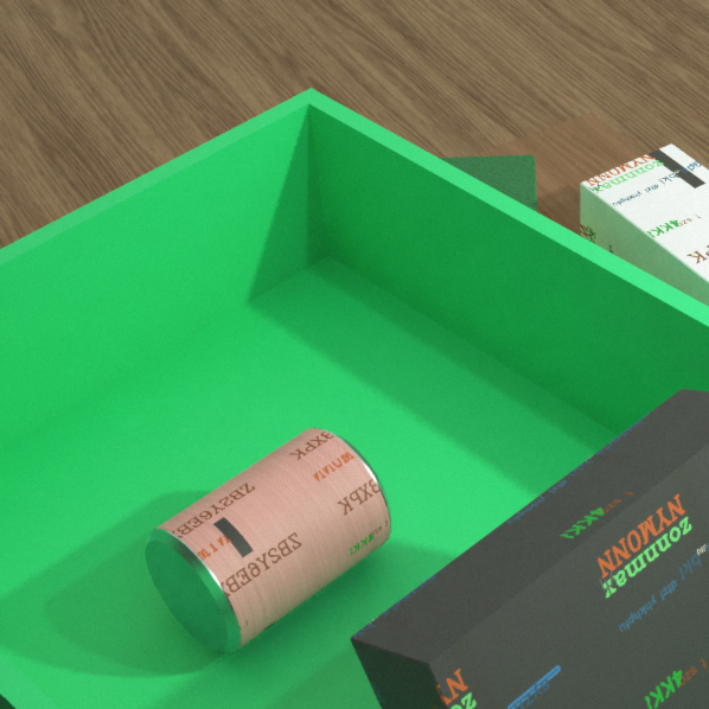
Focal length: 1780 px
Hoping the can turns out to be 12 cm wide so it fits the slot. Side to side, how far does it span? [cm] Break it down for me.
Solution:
Depth ≈ 90.5 cm
Endpoints: (231, 479), (309, 596)
Apparent size = √((309 − 231)² + (596 − 479)²) = 141 px
Real size = depth × apparent size ÷ focal length = 90.5 × 141 ÷ 1780 = 7.2 cm
